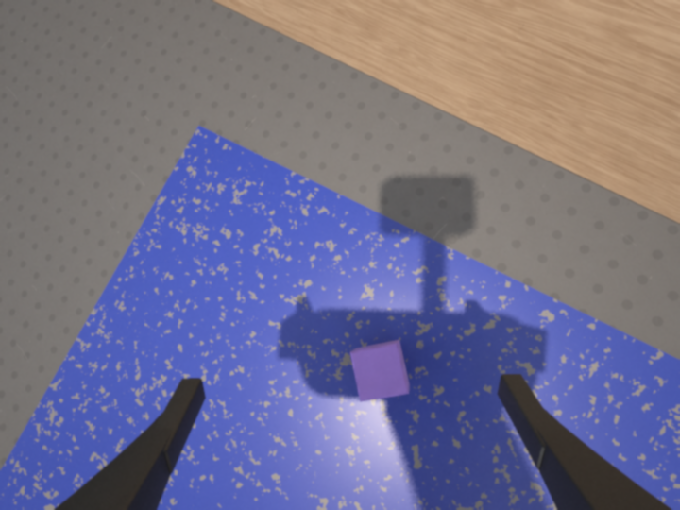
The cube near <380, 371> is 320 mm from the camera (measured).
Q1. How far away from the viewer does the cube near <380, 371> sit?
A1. 320 mm

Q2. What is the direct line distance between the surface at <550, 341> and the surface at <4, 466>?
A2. Approximately 591 mm

